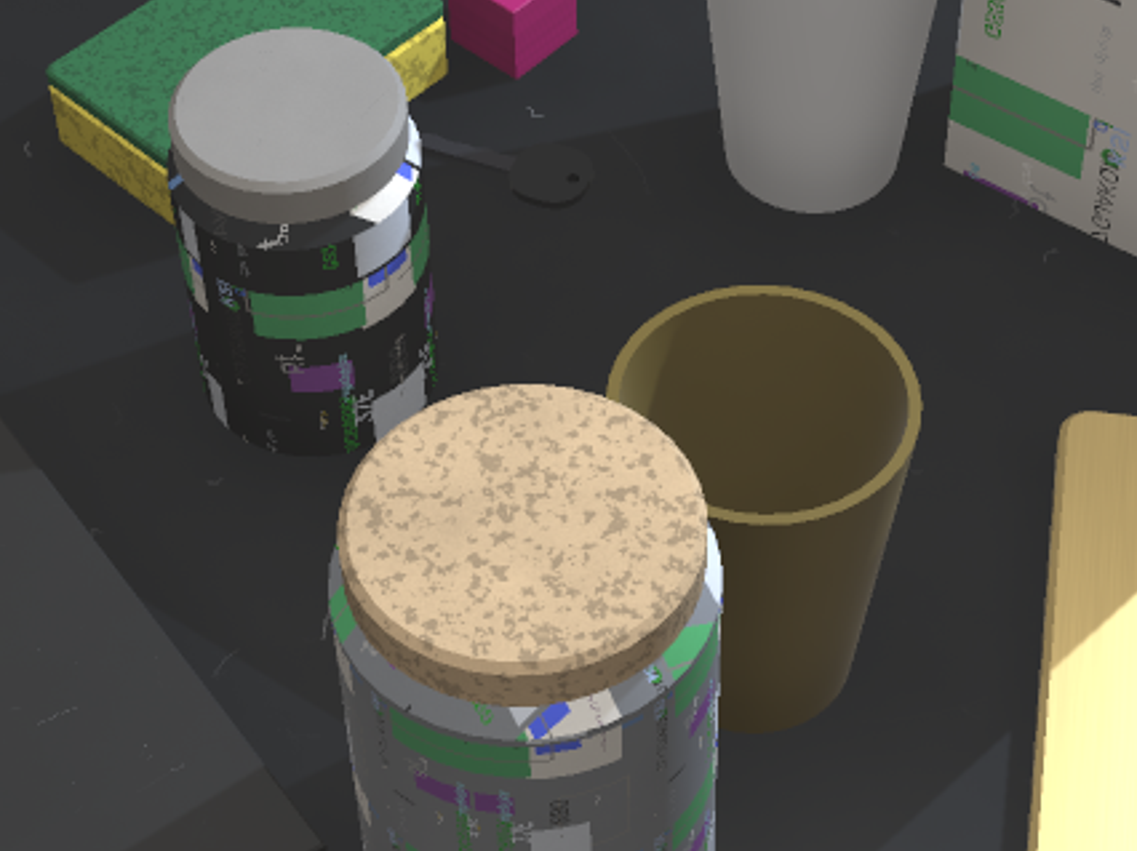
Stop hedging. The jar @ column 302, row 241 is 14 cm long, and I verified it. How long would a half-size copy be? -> 7 cm
